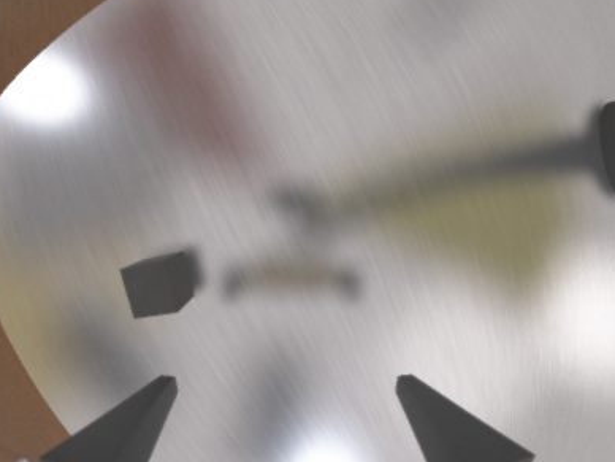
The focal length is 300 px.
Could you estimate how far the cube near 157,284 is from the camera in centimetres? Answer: Roughly 13.2 centimeters
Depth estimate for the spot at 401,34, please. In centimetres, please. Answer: Roughly 15.2 centimeters
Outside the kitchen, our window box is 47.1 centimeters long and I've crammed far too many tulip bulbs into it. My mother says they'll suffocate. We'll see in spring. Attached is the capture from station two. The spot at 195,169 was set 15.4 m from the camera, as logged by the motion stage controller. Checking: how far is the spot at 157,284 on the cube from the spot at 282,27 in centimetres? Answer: Roughly 15.5 centimeters
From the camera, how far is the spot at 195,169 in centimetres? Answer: It looks closer to 15.4 centimeters, so I'd double-check that 15.4 m.
